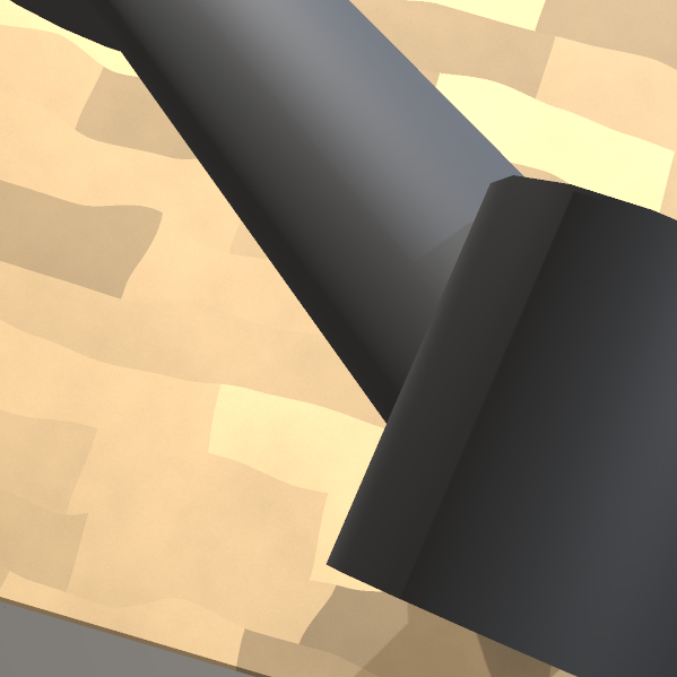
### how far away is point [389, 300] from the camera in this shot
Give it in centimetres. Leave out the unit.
29.1

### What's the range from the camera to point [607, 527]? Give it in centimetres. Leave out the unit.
25.1

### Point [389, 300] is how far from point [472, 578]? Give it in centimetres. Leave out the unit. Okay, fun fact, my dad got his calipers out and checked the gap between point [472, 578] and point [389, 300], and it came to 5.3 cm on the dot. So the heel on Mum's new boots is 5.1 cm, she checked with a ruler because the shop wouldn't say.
5.3

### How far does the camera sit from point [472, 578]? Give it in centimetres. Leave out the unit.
25.1

